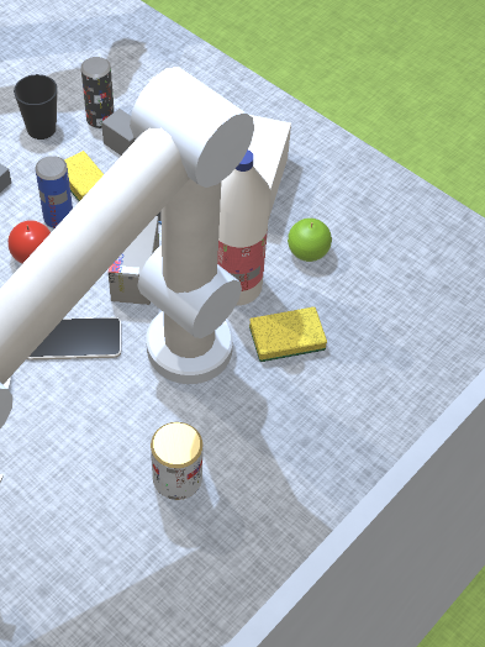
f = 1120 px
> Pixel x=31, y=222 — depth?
around 6.1 feet
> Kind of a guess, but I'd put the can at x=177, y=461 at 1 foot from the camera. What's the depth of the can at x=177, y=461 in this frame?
around 5.1 feet
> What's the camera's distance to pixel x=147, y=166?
around 4.4 feet
